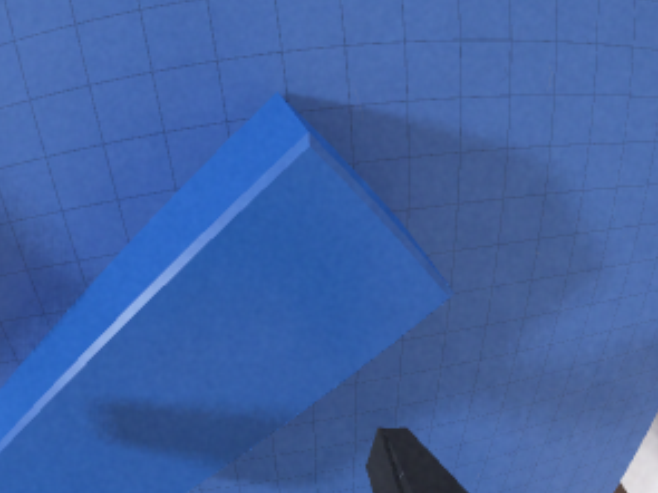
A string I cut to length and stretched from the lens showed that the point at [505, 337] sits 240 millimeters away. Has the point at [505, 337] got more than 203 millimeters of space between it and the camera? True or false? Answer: True.
